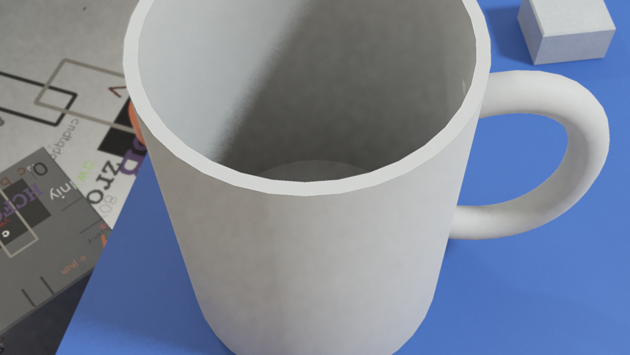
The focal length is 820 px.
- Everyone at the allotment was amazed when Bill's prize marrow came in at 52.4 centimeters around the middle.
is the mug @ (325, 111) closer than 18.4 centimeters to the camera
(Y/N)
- N.
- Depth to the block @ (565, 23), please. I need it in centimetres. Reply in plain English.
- 28.9 centimeters.
